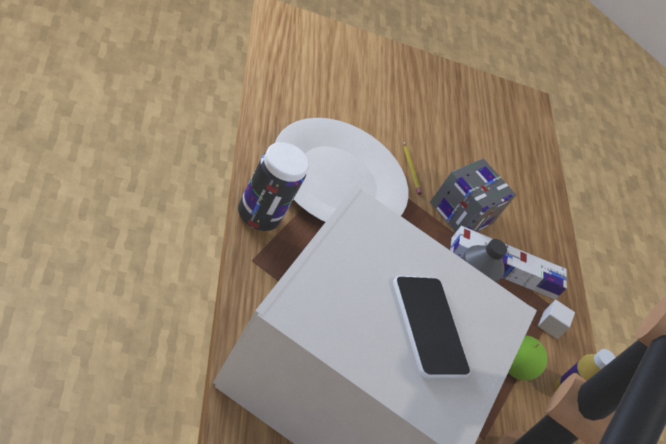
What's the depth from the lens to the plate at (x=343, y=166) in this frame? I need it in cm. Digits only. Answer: 164.3
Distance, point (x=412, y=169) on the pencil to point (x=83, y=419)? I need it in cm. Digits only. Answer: 102.2
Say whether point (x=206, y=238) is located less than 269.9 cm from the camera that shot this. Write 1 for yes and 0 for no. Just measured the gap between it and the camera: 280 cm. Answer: 0
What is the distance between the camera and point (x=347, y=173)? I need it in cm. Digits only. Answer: 171.7
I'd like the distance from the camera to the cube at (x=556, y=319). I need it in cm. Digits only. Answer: 164.1
